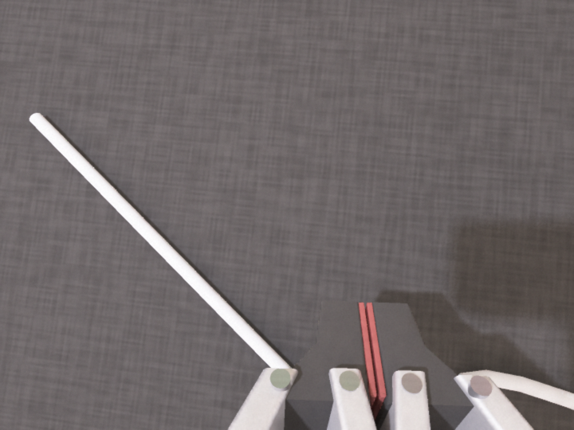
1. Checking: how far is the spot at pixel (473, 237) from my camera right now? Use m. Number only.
0.151
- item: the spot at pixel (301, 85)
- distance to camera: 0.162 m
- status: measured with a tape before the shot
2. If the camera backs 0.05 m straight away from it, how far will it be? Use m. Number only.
0.212
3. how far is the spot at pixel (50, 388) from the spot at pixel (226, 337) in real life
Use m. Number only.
0.074
